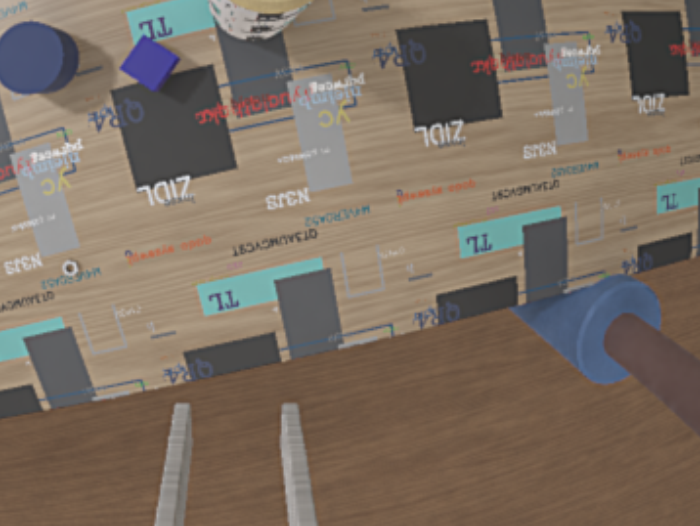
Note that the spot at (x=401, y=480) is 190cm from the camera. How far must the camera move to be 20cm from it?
170cm

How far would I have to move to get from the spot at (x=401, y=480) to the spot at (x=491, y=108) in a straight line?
Roughly 167.4cm

